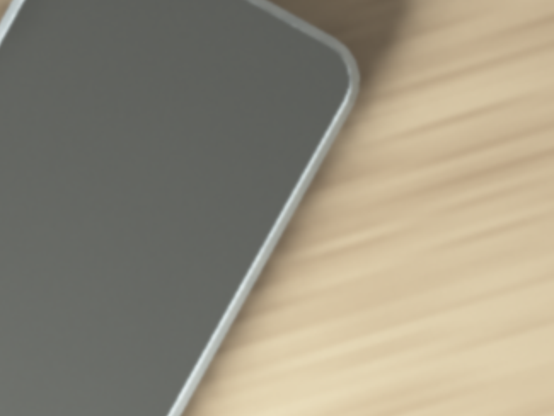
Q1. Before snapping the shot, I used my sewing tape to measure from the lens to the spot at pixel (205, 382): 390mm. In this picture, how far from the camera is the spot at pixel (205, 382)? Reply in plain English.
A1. 390mm.

